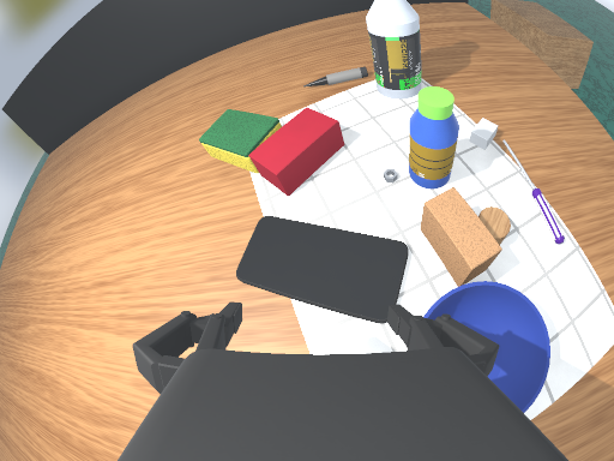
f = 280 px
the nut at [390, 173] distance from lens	28.5 cm
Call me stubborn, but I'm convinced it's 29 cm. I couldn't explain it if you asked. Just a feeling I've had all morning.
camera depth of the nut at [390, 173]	28.5 cm
